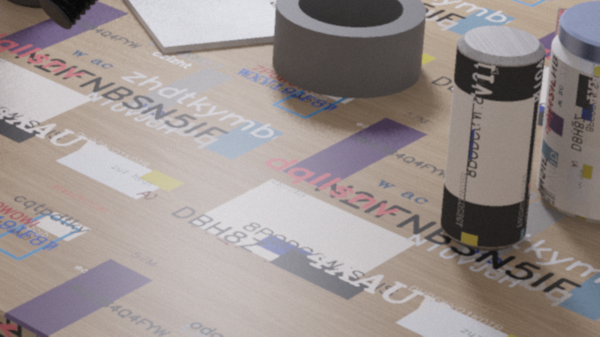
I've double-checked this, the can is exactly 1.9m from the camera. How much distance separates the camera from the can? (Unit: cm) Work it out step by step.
Depth ≈ 190.0 cm (given)
No estimate is needed, so the answer is 190.0 cm.
